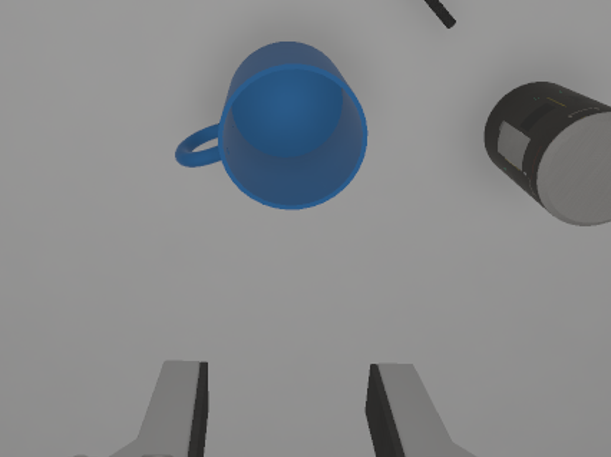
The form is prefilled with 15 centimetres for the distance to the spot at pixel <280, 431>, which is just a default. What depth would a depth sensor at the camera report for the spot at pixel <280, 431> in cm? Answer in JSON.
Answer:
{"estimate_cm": 60}
